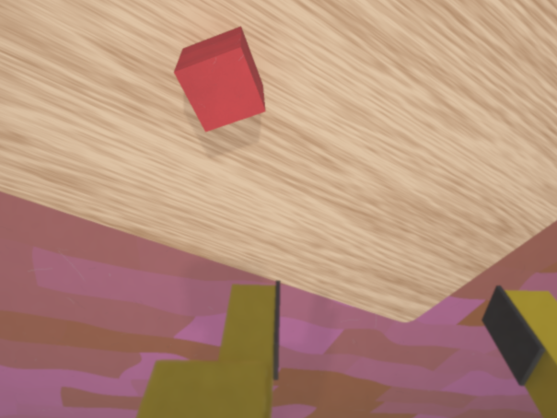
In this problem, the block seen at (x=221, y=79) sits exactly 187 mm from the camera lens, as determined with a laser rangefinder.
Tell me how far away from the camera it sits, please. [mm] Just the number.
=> 187
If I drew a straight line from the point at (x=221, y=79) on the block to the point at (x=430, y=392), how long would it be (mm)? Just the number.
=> 579
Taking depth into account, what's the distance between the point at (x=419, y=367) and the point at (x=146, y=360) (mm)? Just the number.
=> 359
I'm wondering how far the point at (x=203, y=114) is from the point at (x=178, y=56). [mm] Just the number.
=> 43
